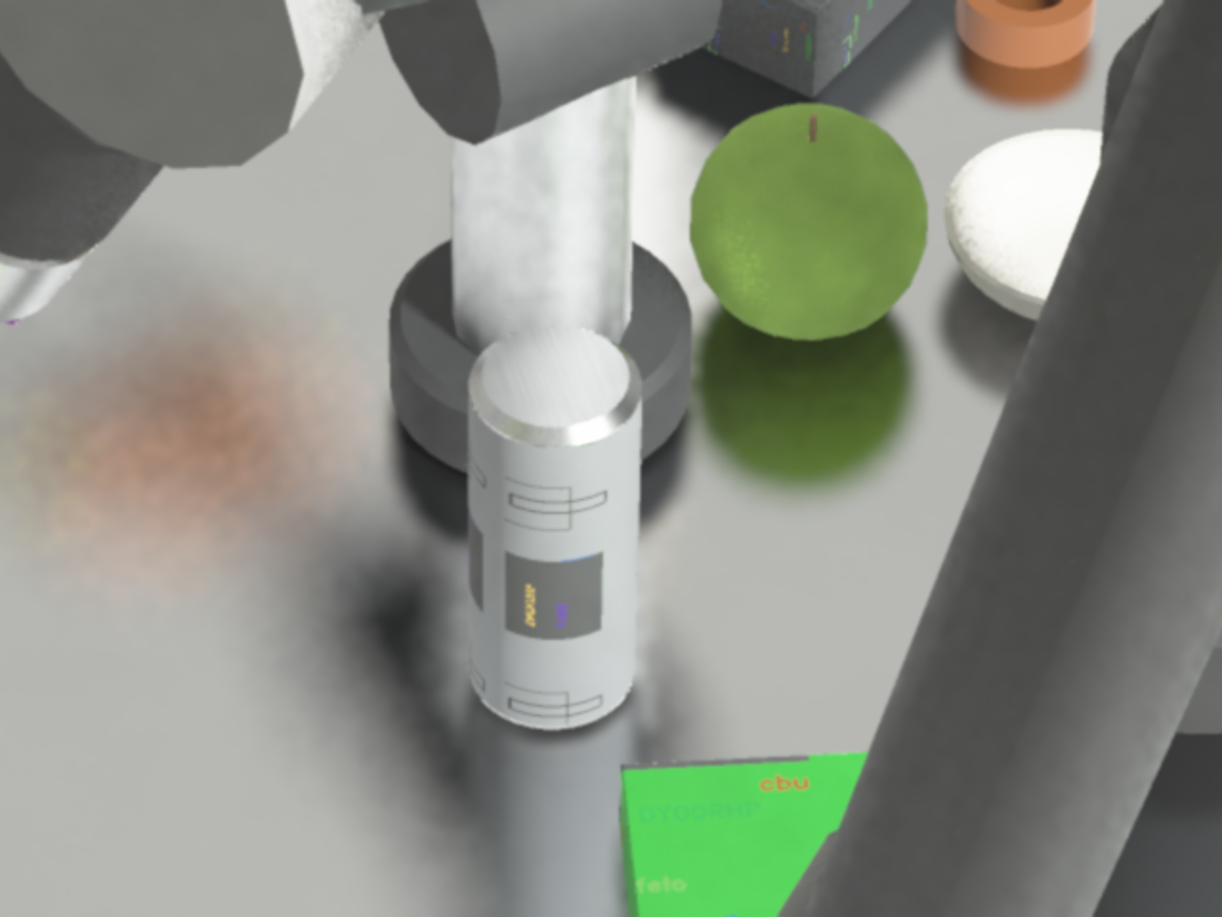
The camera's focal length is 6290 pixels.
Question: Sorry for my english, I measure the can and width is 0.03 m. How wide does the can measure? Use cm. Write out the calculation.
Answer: True size ~ 3.0 cm, as given
No estimate is needed, so the answer is 3.0 cm.
